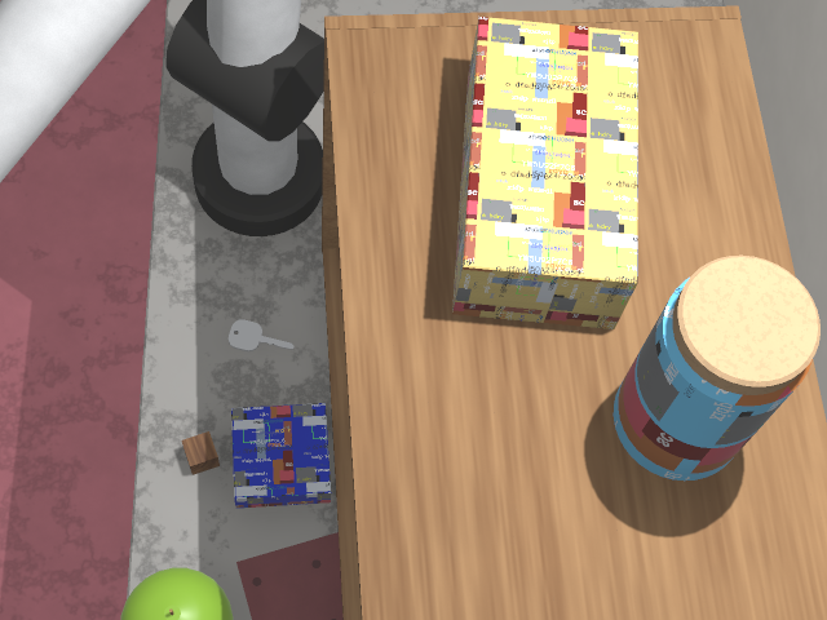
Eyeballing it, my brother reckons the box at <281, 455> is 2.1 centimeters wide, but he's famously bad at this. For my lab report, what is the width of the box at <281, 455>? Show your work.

Distance ≈ 107.1 cm
Opposite edges: (233, 458), (327, 453)
Span in pixels = √((327 − 233)² + (458 − 453)²) = 94 px
Focal length ≈ 1350 px
Real span = distance × span in pixels ÷ focal length = 107.1 × 94 ÷ 1350 = 7.5 cm
